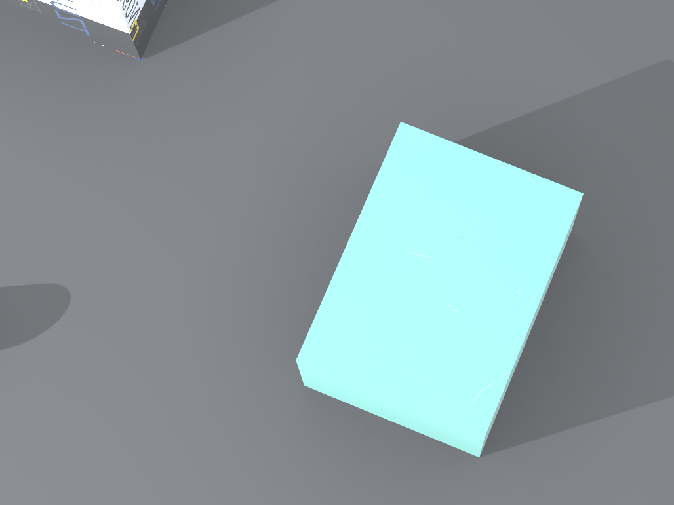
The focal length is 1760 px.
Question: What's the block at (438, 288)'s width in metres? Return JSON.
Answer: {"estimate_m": 0.049}

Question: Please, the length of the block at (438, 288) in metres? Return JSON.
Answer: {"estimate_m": 0.07}

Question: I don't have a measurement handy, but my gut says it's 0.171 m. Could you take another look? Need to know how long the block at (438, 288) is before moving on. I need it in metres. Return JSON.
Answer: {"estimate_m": 0.07}

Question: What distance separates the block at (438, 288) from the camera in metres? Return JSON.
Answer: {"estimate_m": 0.424}

